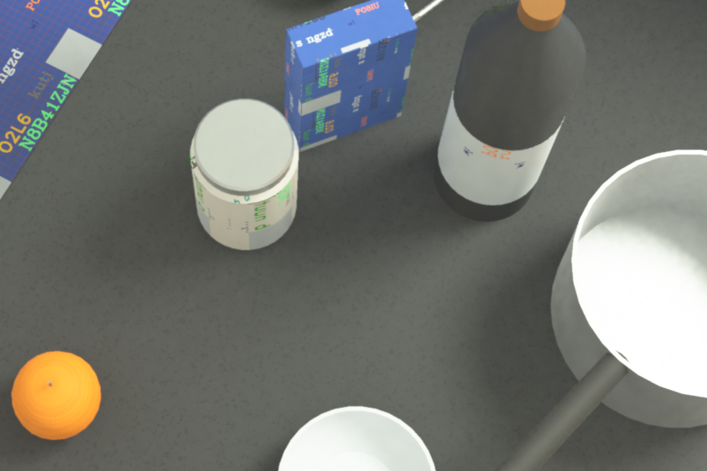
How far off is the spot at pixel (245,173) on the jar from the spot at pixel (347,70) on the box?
About 0.12 m.
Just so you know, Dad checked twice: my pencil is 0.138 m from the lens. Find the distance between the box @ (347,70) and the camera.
The box @ (347,70) sits about 1.215 m away.
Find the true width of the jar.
Maybe 0.082 m.
